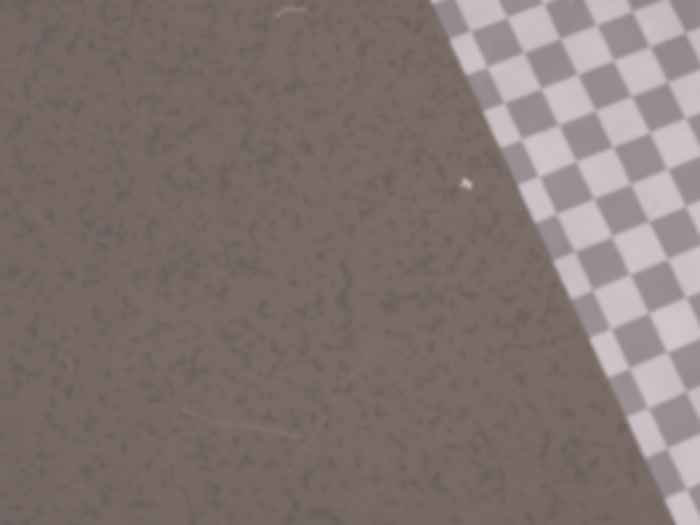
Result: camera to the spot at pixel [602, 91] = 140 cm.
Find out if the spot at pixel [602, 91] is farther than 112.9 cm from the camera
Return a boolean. true
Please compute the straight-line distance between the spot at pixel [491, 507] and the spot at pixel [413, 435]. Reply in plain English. The segment joining the spot at pixel [491, 507] and the spot at pixel [413, 435] has a length of 2.2 cm.
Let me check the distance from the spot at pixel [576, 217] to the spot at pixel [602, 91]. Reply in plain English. Measured in 3D, the distance from the spot at pixel [576, 217] to the spot at pixel [602, 91] is 13.4 cm.
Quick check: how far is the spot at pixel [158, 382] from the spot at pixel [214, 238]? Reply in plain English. A string stretched from the spot at pixel [158, 382] to the spot at pixel [214, 238] would measure 3.4 cm.
